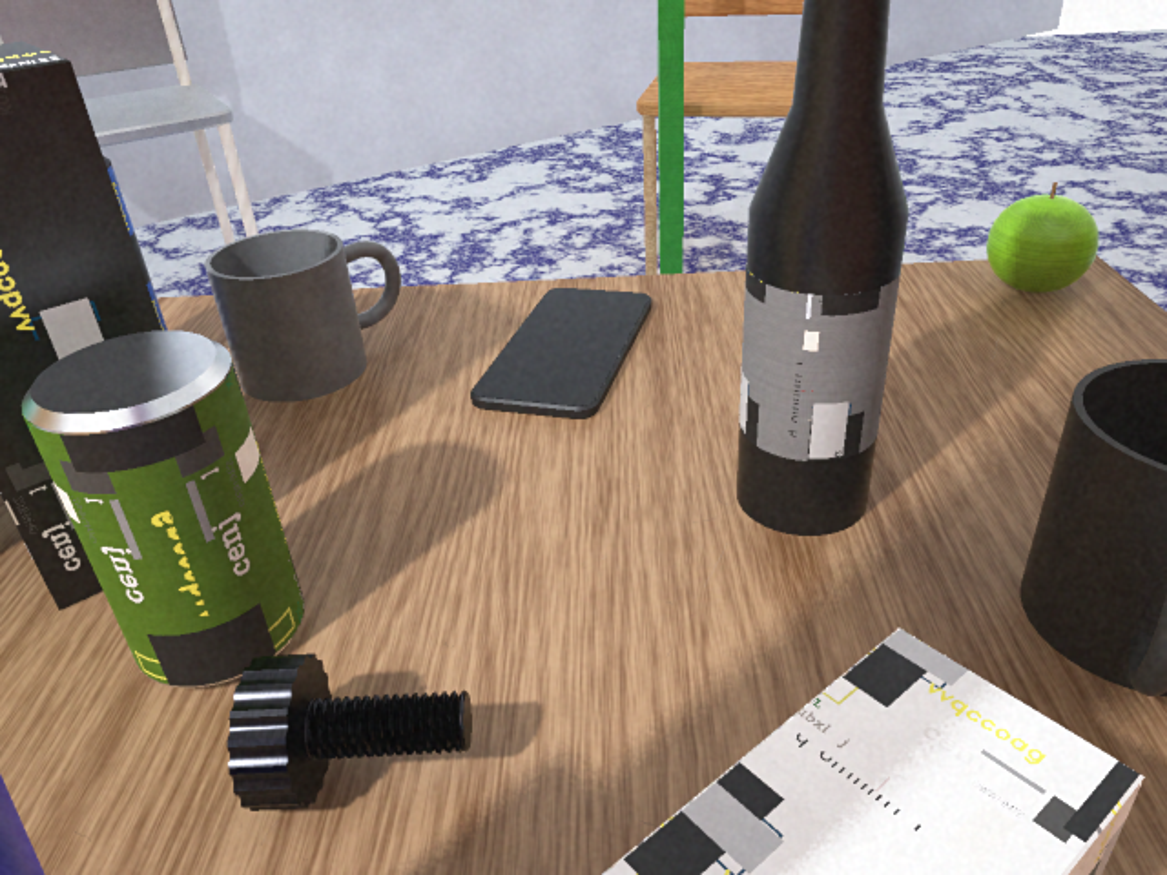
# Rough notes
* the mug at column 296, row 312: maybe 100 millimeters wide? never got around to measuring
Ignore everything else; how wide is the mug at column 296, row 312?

Just about 112 millimeters.

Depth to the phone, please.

The camera is 541 millimeters from the phone.

